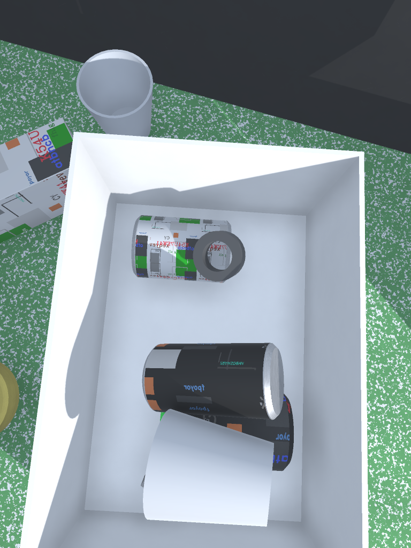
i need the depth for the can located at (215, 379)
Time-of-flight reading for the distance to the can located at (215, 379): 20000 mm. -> It looks closer to 328 mm, so I'd double-check that 20000 mm.
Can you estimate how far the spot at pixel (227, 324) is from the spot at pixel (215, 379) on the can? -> 155 mm
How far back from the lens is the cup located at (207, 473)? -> 289 mm
